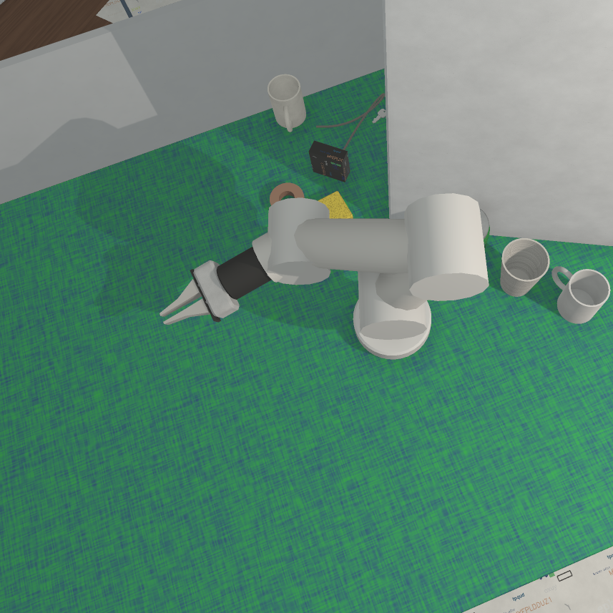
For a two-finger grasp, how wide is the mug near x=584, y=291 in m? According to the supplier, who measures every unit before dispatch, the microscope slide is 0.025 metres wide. Approximately 0.08 metres.
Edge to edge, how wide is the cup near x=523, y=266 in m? Approximately 0.11 metres.
